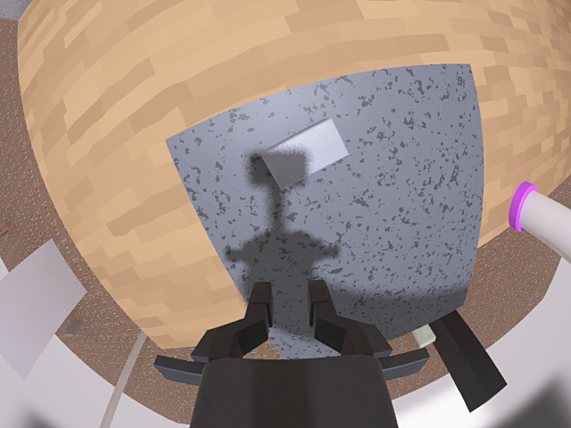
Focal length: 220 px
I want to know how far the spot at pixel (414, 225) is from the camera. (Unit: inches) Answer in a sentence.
Measured from the camera, the spot at pixel (414, 225) is 9.4in away.
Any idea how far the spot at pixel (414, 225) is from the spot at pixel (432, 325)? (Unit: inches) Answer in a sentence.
Going straight from the spot at pixel (414, 225) to the spot at pixel (432, 325) covers 77in.
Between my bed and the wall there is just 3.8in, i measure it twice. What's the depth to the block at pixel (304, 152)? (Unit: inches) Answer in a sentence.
The camera depth at the block at pixel (304, 152) is 6.8in.
